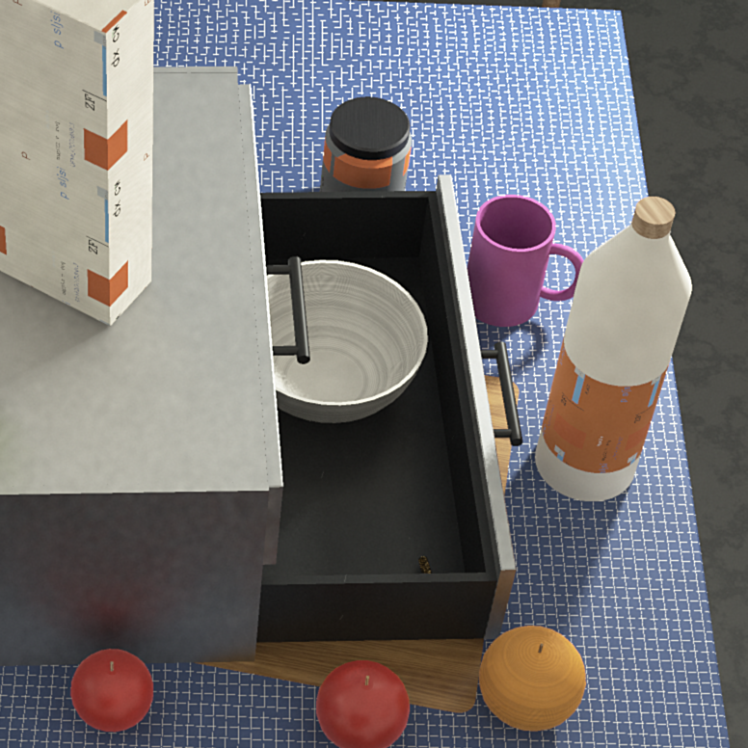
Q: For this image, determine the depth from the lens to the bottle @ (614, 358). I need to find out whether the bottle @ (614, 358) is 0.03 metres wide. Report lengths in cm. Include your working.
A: Actual span ≈ 8.6 cm
Edge pixels: (565, 332), (668, 364)
Span in the image = √((668 - 565)² + (364 - 332)²) = 108 px
Focal length ≈ 2050 px
Depth = focal length · actual span / span in the image = 2050 · 8.6 / 108 = 163.2 cm
